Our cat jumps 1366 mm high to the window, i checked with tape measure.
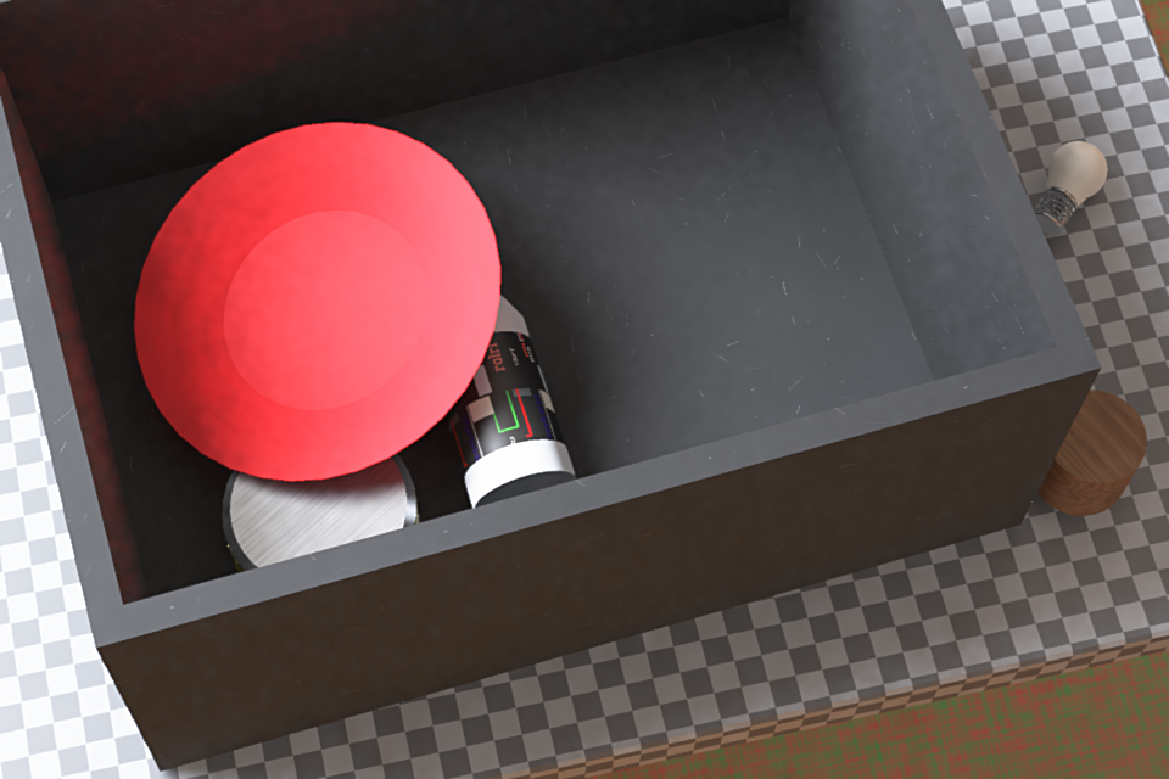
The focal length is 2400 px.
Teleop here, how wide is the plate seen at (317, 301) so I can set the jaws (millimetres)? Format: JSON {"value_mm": 169}
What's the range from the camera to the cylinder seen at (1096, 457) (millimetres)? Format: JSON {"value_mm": 1065}
